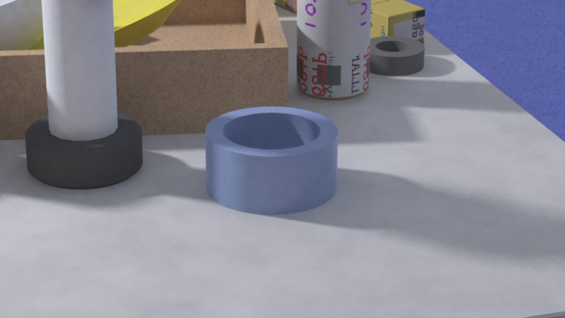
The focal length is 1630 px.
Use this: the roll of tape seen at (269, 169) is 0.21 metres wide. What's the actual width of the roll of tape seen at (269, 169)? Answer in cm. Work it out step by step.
True size ≈ 21.0 cm (as stated)
Answer: 21.0 cm
